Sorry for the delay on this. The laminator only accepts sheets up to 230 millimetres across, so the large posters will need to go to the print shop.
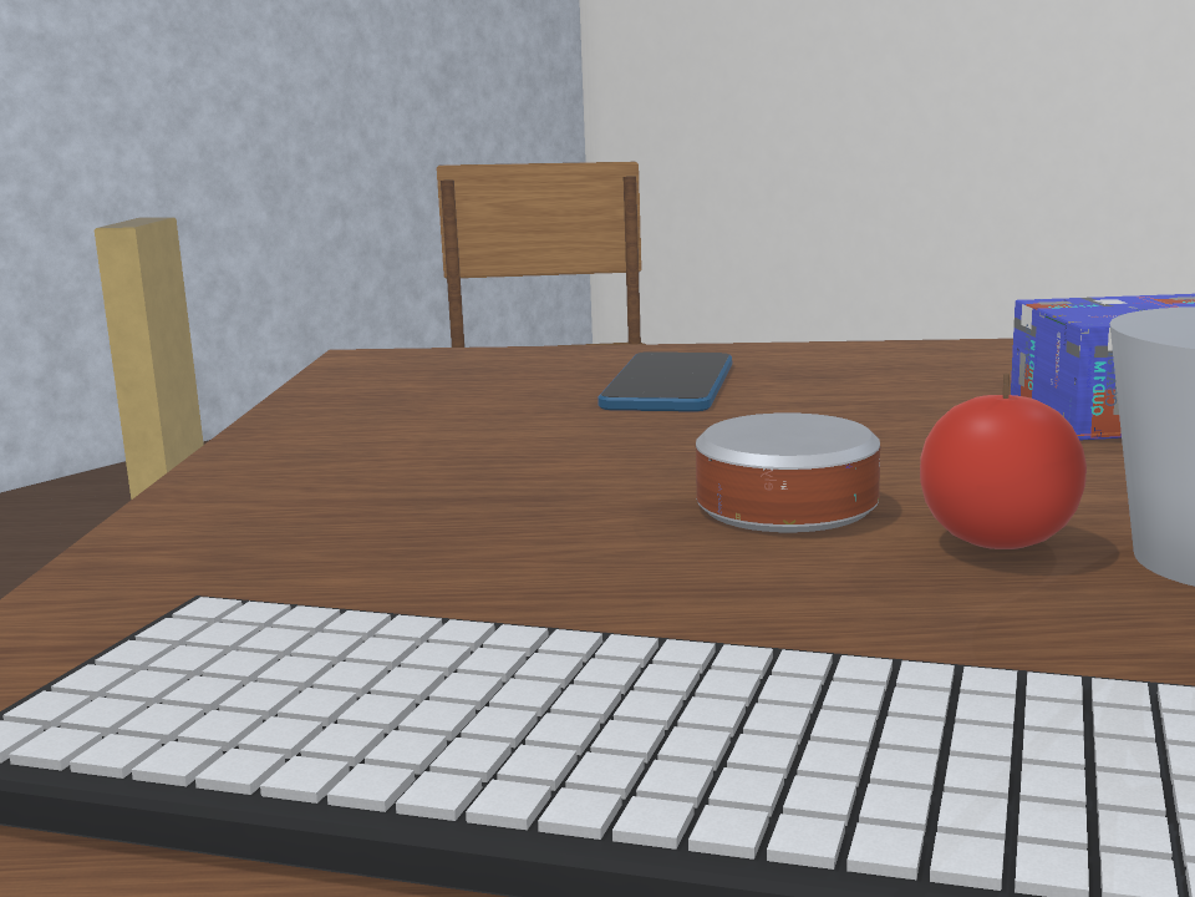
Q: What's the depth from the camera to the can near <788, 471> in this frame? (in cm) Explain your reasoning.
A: Actual span ≈ 8.2 cm
Edge pixels: (696, 472), (879, 472)
Apparent span = 879 − 696 = 183 px
Focal length ≈ 1310 px
Depth = focal length × actual span / apparent span = 1310 × 8.2 / 183 = 58.7 cm
